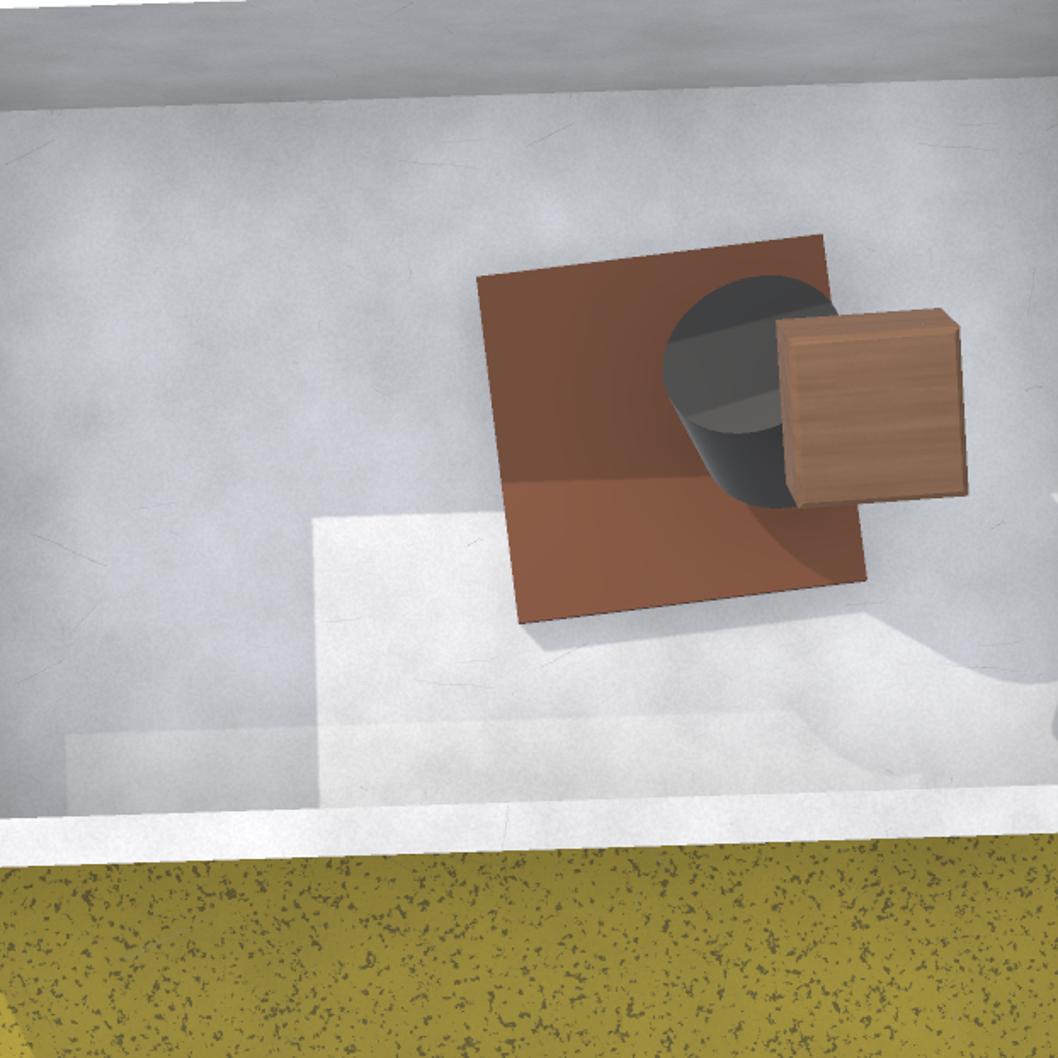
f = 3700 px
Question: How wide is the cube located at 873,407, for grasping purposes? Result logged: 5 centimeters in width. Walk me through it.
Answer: Physical size ≈ 5.0 cm (from the question)
No estimate is needed, so the answer is 5.0 cm.
